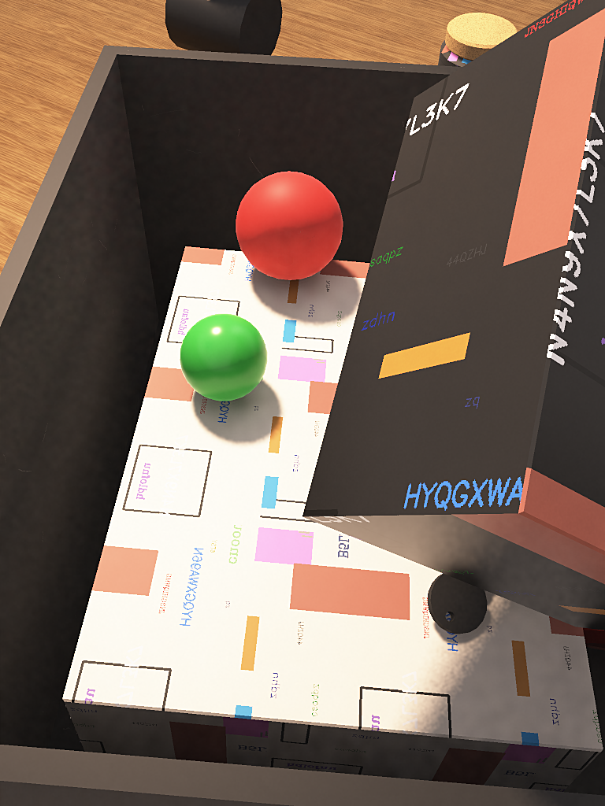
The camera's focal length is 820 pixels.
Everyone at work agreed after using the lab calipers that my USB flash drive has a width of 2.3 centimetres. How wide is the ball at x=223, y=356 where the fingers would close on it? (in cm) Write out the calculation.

Depth ≈ 39.2 cm
Endpoints: (180, 357), (266, 357)
Size in the image = 266 - 180 = 86 px
Real size = depth * size in the image / focal length = 39.2 * 86 / 820 = 4.1 cm
